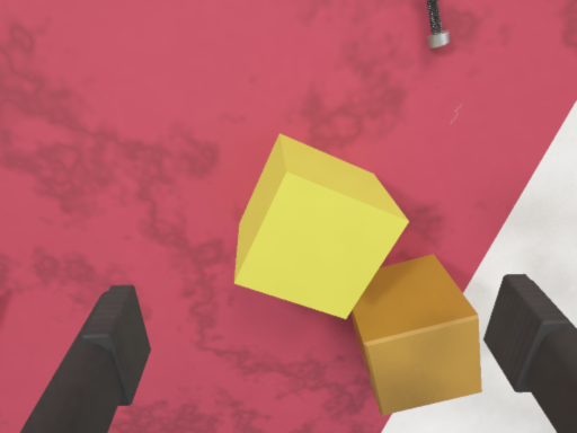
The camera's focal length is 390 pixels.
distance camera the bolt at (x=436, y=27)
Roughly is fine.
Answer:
14 centimetres.
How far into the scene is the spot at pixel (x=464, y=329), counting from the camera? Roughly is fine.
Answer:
15 centimetres.
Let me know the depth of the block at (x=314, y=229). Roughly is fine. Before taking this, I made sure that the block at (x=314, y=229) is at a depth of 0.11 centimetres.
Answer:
It looks closer to 12 centimetres, so I'd double-check that 0.11 centimetres.
